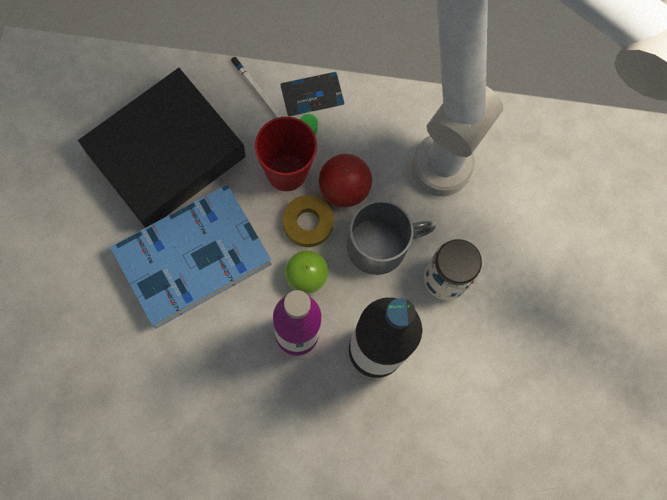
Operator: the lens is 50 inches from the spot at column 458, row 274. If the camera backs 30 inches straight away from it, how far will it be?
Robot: 80 inches
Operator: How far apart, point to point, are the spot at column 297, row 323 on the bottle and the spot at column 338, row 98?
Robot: roughly 17.8 inches
